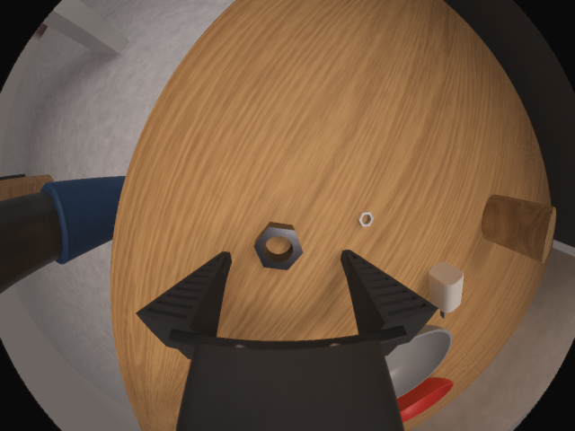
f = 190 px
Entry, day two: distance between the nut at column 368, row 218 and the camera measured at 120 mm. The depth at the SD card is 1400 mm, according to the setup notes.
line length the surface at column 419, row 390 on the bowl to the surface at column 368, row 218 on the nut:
292 mm.
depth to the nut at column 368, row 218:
120 mm.
